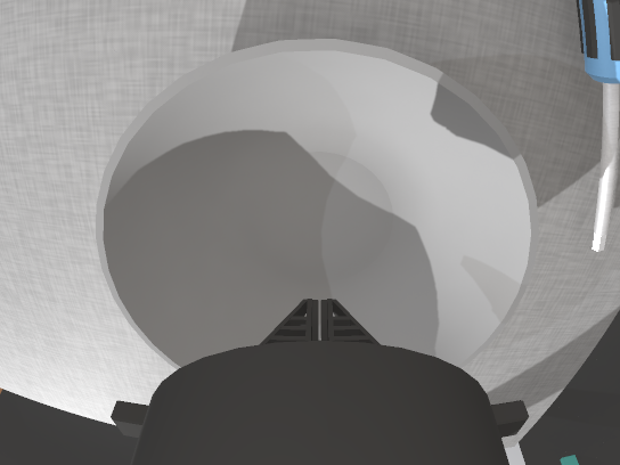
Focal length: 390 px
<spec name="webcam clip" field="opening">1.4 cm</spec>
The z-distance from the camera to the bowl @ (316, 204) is 15.7 cm.
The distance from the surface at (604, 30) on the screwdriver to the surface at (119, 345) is 29.1 cm.
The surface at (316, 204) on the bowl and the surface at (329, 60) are 6.9 cm apart.
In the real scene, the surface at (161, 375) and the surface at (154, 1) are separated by 21.3 cm, point to point.
